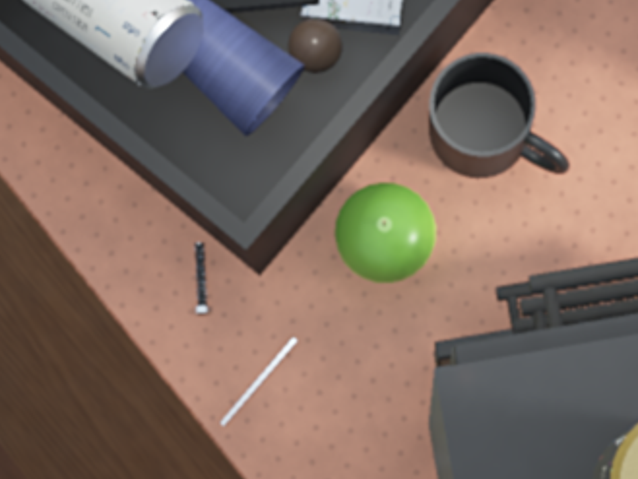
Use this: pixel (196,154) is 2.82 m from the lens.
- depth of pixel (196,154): 2.82 m.
